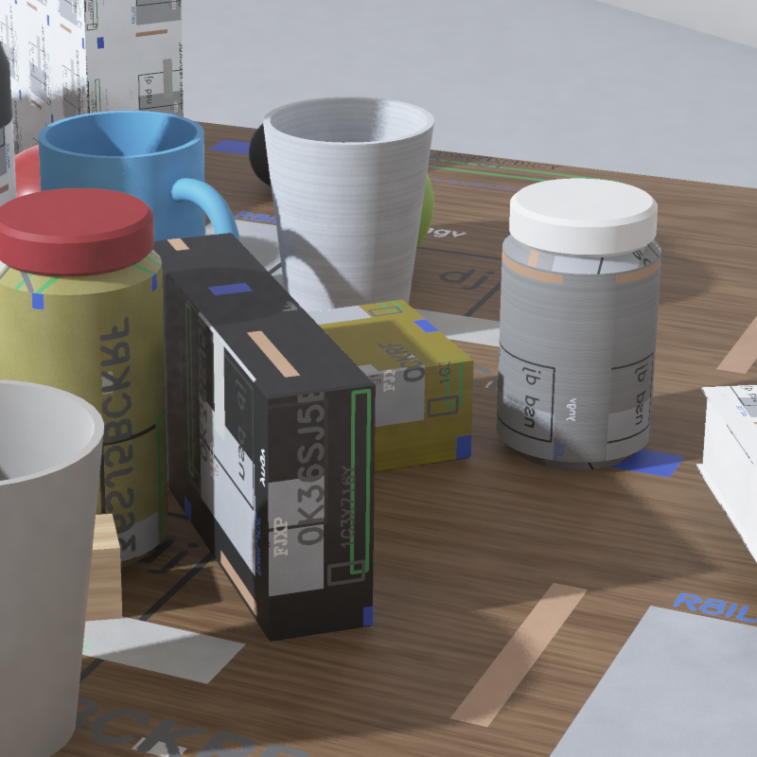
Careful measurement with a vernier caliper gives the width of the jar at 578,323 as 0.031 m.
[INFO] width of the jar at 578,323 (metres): 0.031
